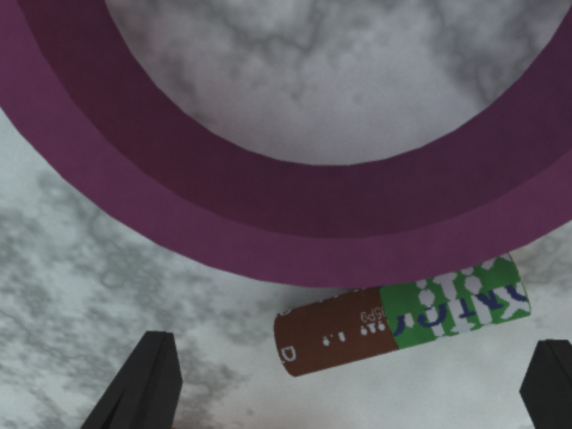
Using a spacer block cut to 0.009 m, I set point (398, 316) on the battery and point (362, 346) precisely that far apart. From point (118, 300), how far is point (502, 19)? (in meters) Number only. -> 0.09
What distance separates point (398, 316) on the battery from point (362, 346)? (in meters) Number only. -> 0.009
